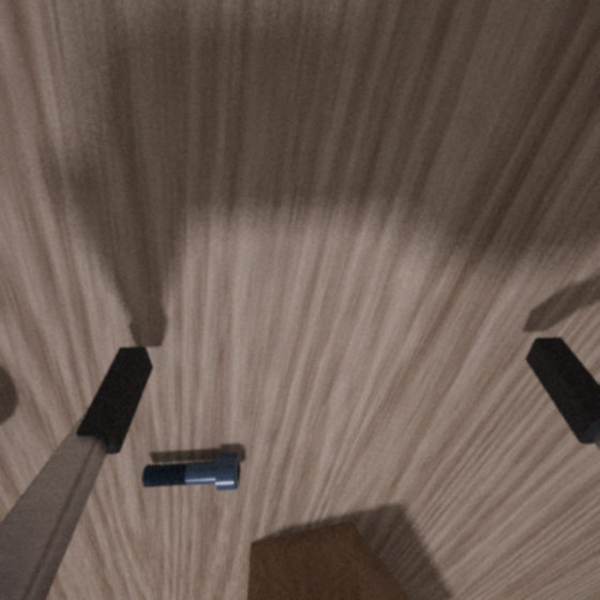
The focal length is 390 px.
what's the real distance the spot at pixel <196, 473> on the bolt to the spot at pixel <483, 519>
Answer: 0.141 meters or so.
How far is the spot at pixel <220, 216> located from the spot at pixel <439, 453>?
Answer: They're about 0.124 meters apart.
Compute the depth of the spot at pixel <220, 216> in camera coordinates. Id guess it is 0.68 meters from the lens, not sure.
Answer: Its depth is about 0.089 meters.
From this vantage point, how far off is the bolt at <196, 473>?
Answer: 0.139 meters from the camera.
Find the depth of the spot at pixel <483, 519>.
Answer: 0.185 meters from the camera.
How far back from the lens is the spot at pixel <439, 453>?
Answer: That's 0.15 meters.
